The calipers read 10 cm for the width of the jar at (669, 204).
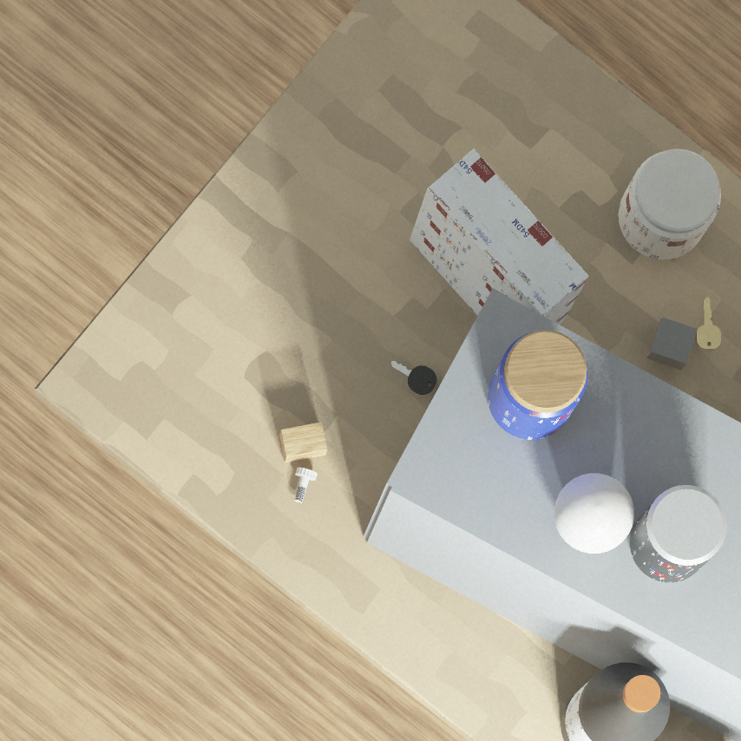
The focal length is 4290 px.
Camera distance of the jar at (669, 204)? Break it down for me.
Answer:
Real size: about 10.0 cm (given)
Opposite edges: (633, 179), (706, 228)
Size in the image = sqrt((706 - 633)^2 + (228 - 179)^2) = 88 px
Depth = focal length * real size / size in the image = 4290 * 10.0 / 88 = 487.5 cm
